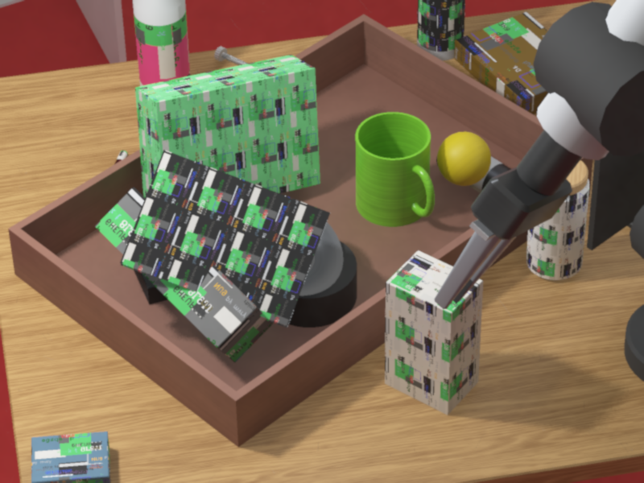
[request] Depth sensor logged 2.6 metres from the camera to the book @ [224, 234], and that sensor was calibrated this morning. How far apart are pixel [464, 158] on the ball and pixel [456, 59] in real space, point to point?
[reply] 0.3 metres
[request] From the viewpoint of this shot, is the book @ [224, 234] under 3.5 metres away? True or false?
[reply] true
